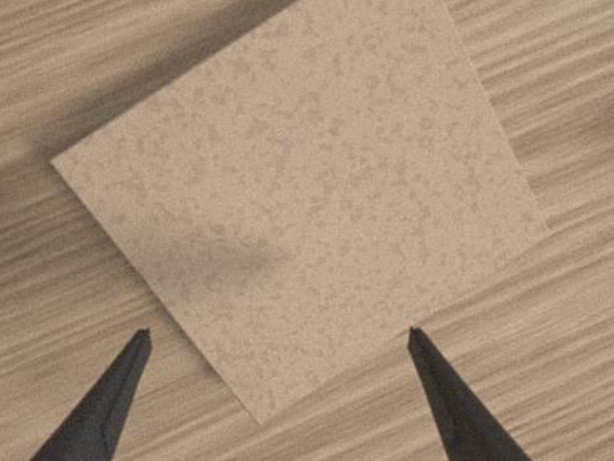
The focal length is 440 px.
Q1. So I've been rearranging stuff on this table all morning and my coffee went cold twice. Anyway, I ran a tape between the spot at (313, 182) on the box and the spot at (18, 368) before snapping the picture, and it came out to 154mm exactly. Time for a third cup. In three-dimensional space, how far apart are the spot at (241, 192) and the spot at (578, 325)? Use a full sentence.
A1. A string stretched from the spot at (241, 192) to the spot at (578, 325) would measure 199mm.

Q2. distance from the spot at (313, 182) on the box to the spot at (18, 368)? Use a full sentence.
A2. The segment joining the spot at (313, 182) on the box and the spot at (18, 368) has a length of 154mm.

